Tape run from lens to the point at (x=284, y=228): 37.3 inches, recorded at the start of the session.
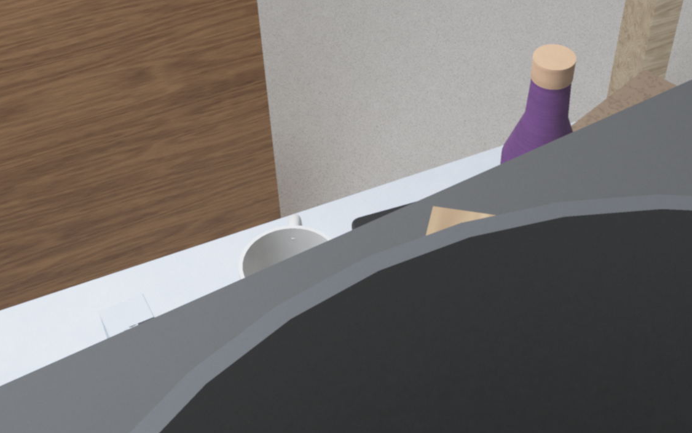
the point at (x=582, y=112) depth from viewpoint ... 104.6 inches.
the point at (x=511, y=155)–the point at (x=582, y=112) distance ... 72.4 inches.
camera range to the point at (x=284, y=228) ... 37.3 inches.
